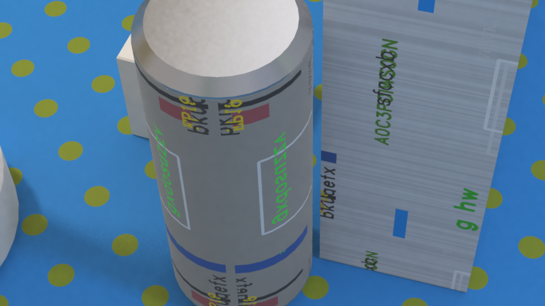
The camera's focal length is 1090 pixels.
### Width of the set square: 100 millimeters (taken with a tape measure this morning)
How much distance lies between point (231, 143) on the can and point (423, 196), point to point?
84 millimeters

